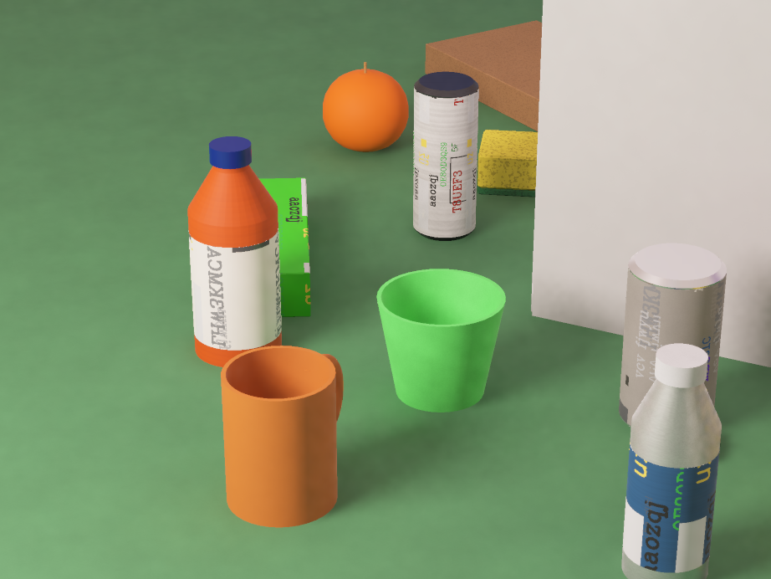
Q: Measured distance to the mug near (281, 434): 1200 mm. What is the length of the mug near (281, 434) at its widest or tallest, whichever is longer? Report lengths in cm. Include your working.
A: Depth = 120.0 cm (from the question)
Endpoints: (282, 345), (282, 526)
Size in pixels = 526 - 345 = 181 px
Focal length ≈ 1870 px
Physical size = depth * size in pixels / focal length = 120.0 * 181 / 1870 = 11.6 cm
